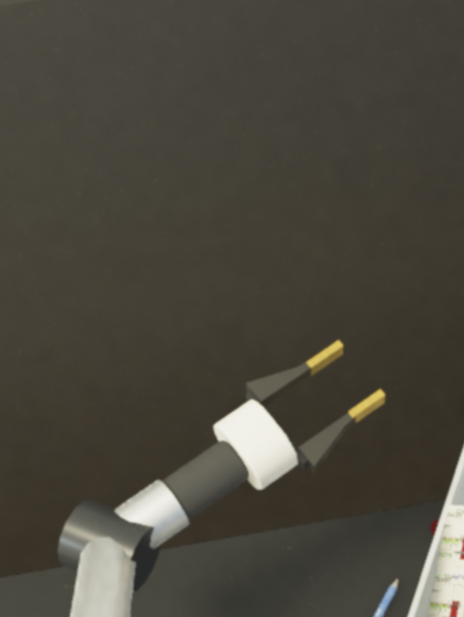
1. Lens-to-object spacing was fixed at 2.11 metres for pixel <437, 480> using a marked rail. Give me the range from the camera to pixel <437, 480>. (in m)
2.11 metres
